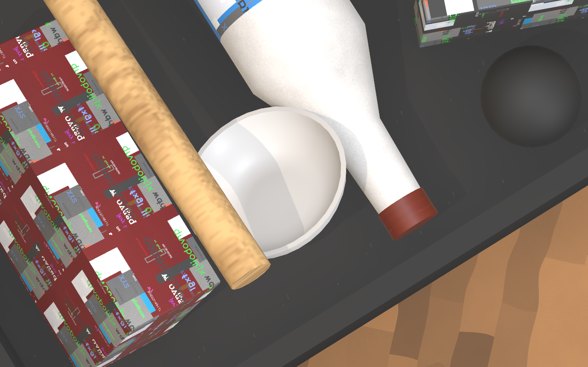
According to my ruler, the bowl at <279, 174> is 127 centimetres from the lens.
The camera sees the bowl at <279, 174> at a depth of 127 centimetres.
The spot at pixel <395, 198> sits 125 centimetres from the camera.
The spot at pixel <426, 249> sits 123 centimetres from the camera.
